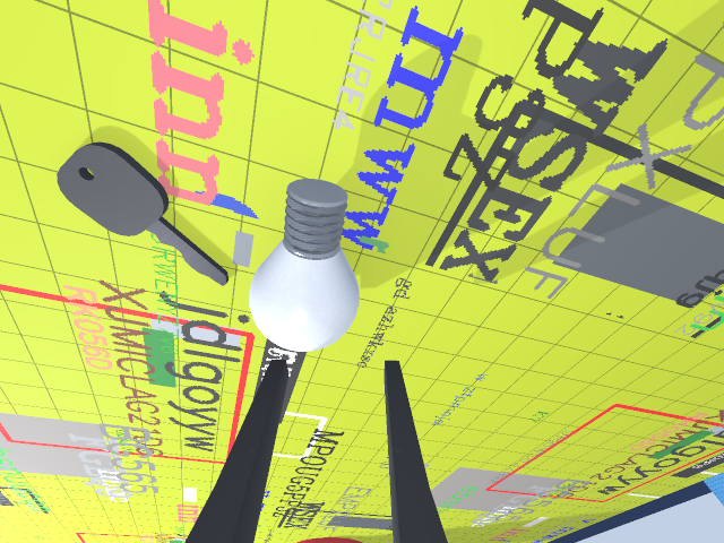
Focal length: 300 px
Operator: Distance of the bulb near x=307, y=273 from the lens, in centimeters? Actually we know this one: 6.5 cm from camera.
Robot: 6.5 cm
